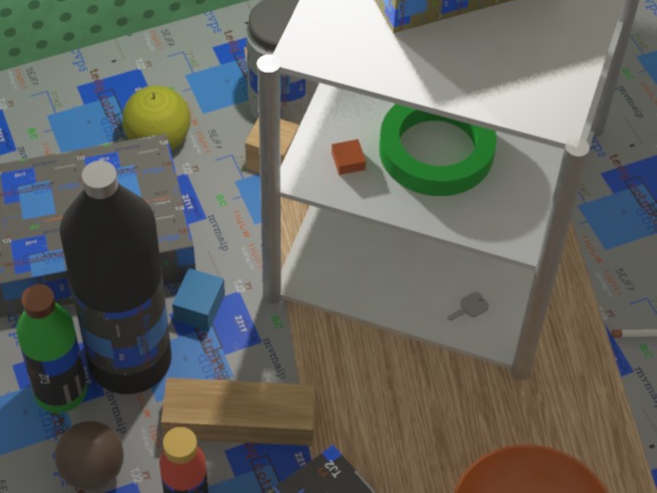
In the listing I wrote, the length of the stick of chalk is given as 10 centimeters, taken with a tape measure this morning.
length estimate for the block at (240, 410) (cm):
15
